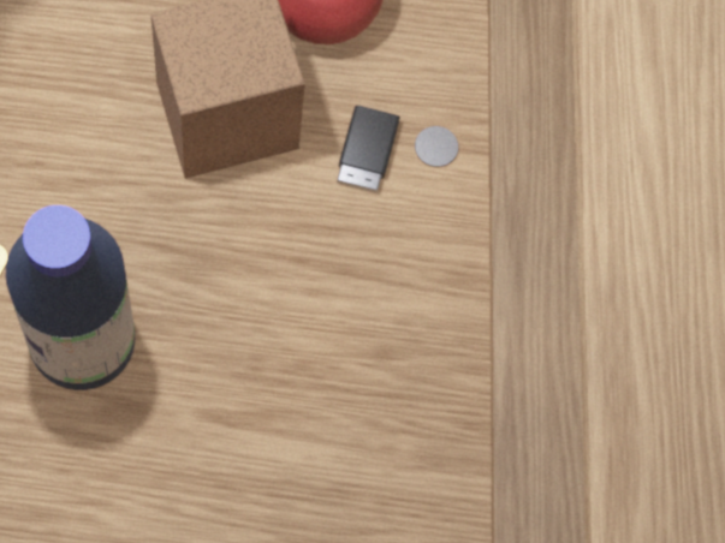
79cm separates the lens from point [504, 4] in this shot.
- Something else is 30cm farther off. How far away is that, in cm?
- 109cm
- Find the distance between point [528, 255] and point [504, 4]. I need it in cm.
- 11cm
